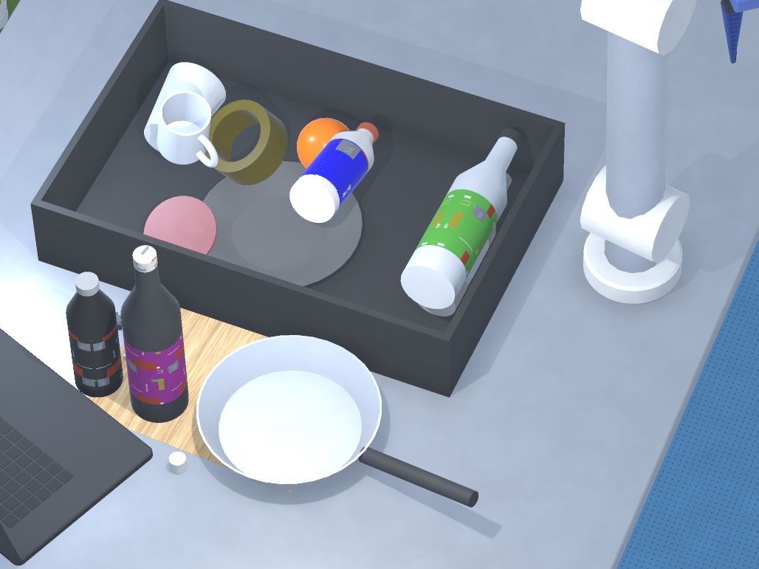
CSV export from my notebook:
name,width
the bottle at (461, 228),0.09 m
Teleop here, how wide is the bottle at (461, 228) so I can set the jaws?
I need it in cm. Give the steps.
Physical span ≈ 9.0 cm, as given
Answer: 9.0 cm
